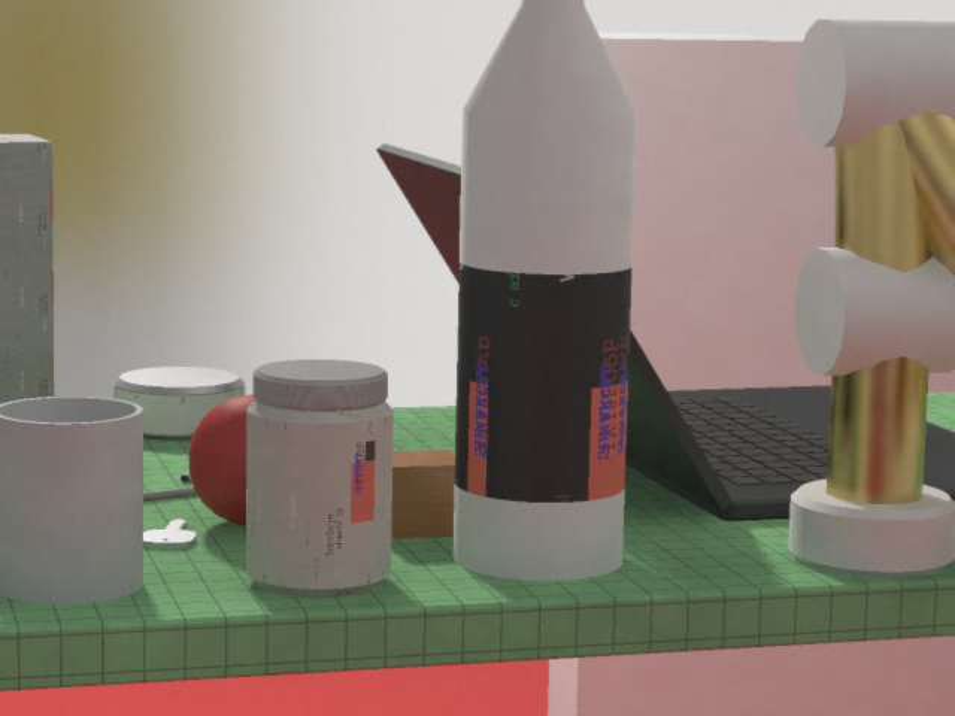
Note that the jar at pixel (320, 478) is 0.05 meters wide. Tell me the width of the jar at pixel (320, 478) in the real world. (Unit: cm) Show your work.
Physical size = 5.0 cm, as given
No estimate is needed, so the answer is 5.0 cm.
